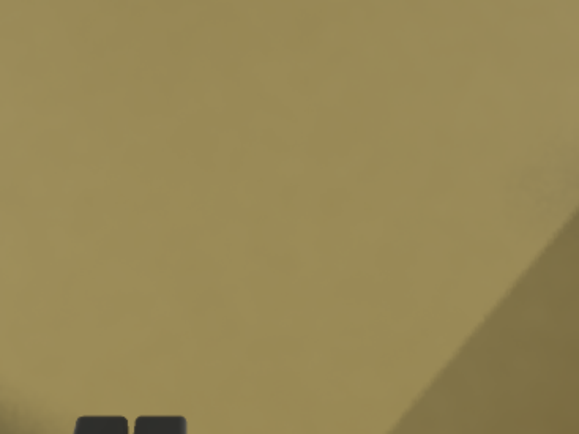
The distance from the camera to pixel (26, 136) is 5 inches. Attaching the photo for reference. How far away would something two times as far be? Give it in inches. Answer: 10
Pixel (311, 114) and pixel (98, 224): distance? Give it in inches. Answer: 1.4
